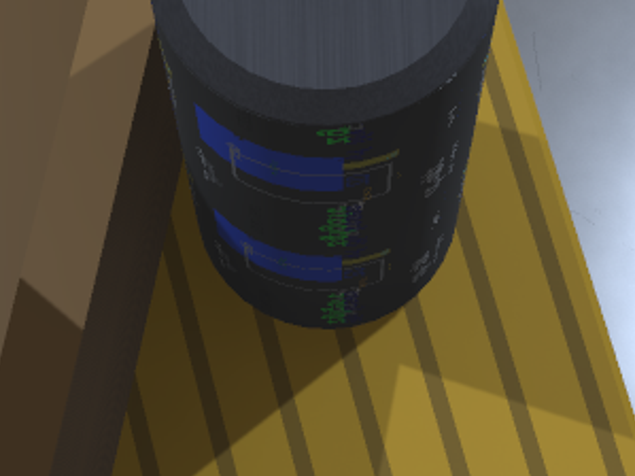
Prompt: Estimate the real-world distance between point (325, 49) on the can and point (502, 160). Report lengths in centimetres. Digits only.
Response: 14.1

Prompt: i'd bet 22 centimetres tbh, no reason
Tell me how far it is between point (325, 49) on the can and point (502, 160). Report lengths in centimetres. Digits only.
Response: 14.1

